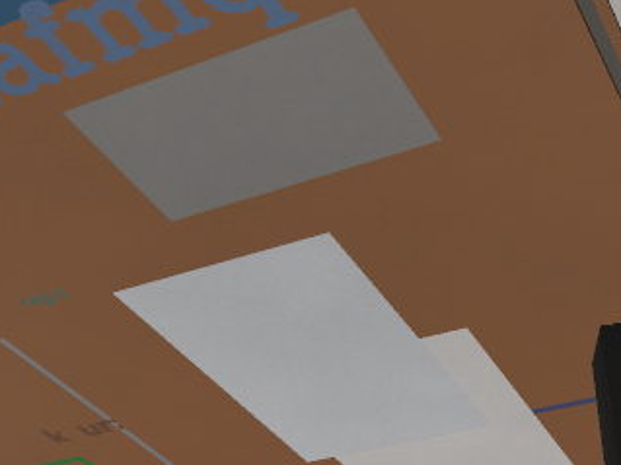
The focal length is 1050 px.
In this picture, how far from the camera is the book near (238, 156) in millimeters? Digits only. 119
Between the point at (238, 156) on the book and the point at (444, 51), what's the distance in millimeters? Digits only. 28
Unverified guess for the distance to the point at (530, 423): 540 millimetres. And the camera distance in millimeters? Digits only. 159
